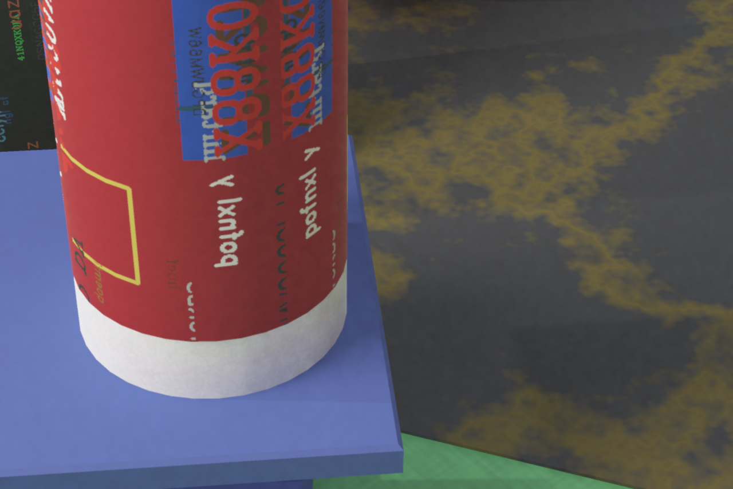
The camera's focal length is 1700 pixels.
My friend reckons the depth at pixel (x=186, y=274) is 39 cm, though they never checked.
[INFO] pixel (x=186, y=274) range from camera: 31 cm
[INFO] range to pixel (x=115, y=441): 32 cm
